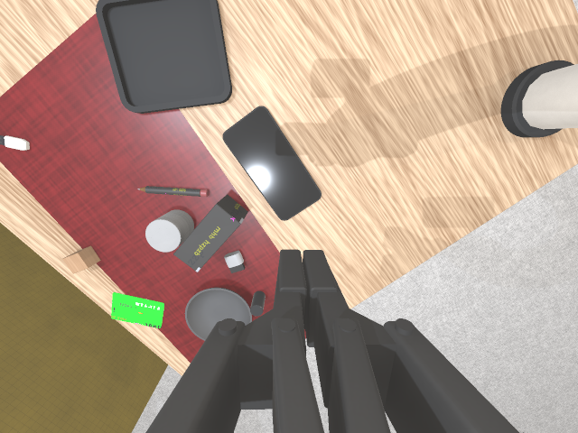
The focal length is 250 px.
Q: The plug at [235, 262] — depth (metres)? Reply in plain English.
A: The plug at [235, 262] is at a depth of 0.383 m.
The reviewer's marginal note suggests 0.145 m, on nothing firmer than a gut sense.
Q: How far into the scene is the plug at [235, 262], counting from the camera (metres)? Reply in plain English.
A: The camera depth at the plug at [235, 262] is 0.383 m.
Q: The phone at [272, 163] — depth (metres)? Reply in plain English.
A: The camera depth at the phone at [272, 163] is 0.348 m.
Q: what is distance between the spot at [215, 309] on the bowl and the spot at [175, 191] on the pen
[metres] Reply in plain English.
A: The straight-line distance between the spot at [215, 309] on the bowl and the spot at [175, 191] on the pen is 0.207 m.
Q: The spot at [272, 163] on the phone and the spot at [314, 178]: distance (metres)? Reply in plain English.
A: As the crow flies, the spot at [272, 163] on the phone to the spot at [314, 178] is 0.065 m.
